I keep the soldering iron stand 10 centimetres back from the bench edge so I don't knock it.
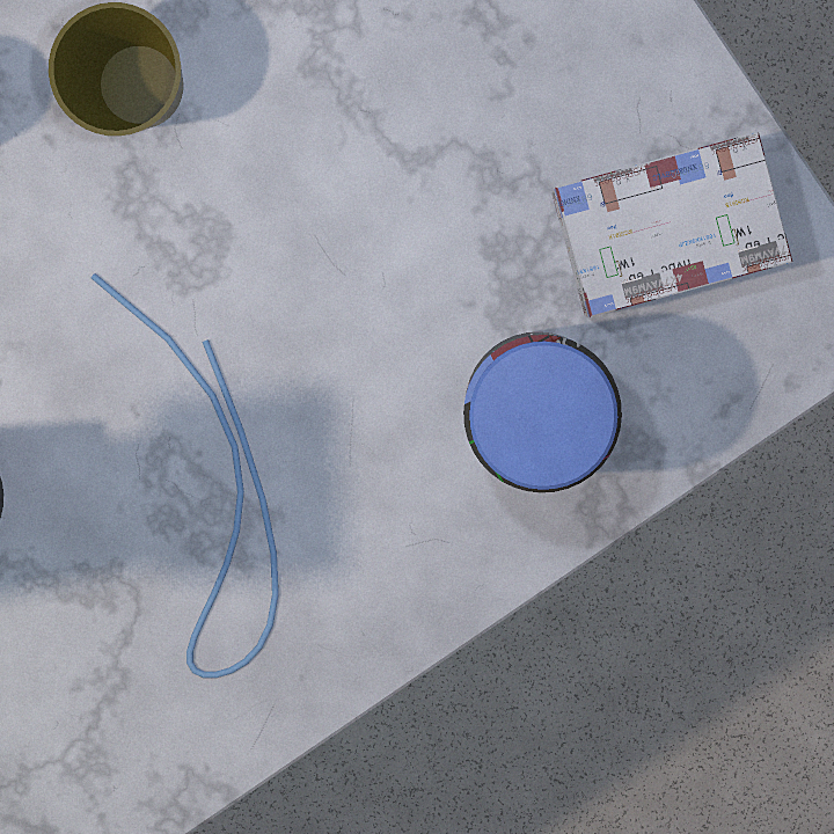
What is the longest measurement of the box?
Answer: 12 centimetres
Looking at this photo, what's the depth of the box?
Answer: 117.4 centimetres
